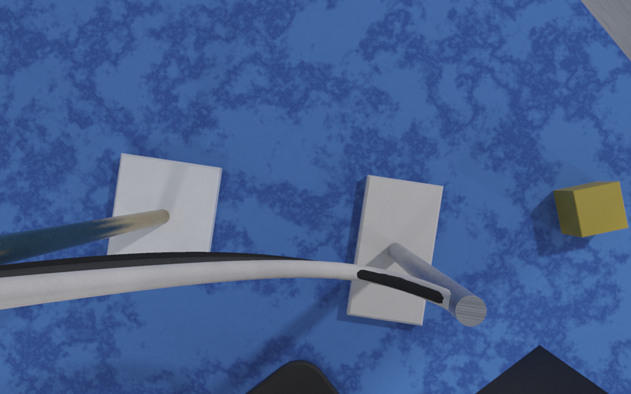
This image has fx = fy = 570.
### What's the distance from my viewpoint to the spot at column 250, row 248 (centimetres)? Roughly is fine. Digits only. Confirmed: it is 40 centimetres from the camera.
40

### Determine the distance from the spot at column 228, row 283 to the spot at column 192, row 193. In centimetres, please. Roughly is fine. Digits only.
7

